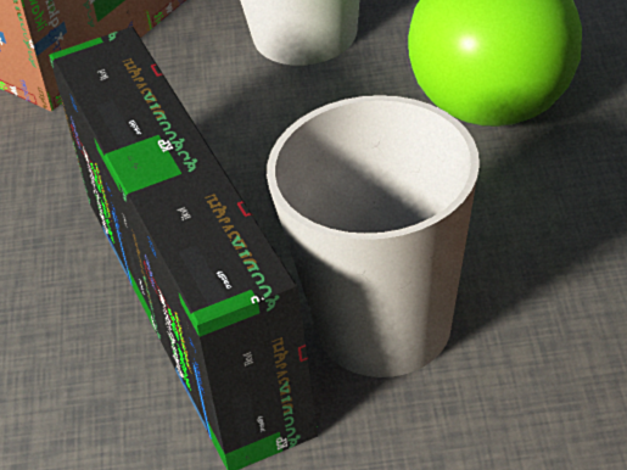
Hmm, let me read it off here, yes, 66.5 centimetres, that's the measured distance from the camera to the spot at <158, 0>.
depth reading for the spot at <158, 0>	66.5 centimetres.
